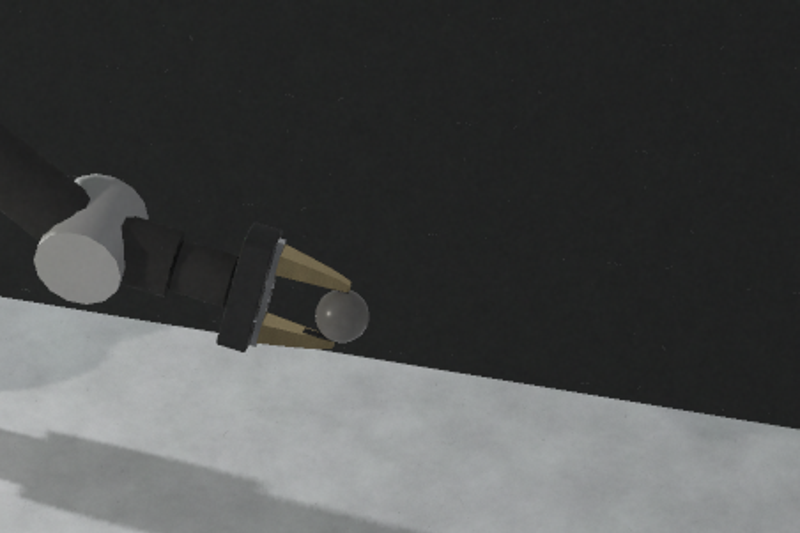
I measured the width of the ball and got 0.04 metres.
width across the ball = 0.04 metres
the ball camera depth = 3.57 metres
